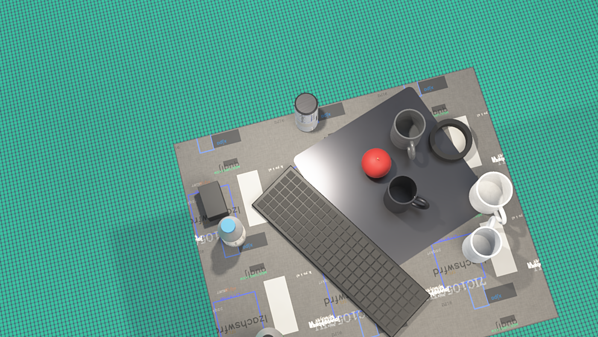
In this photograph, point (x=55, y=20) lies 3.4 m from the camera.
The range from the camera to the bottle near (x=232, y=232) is 1.91 m.
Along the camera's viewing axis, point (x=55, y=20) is 3.4 m out.
